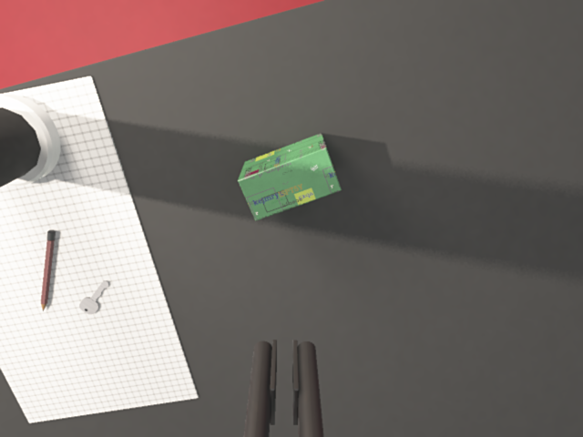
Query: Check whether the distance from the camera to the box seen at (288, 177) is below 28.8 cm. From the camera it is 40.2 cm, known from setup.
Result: No
